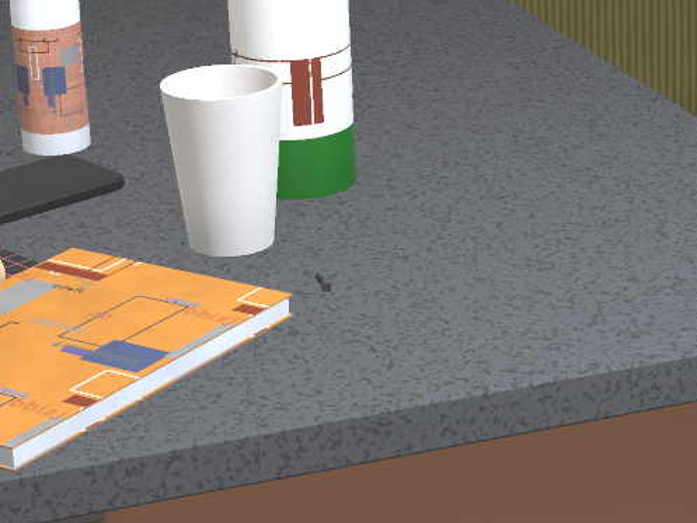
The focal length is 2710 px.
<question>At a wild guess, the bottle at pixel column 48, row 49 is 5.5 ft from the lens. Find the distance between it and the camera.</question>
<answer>The camera sees the bottle at pixel column 48, row 49 at a depth of 5.9 ft.</answer>
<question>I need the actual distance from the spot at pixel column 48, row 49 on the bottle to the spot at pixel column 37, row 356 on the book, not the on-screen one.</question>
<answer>The segment joining the spot at pixel column 48, row 49 on the bottle and the spot at pixel column 37, row 356 on the book has a length of 1.3 ft.</answer>
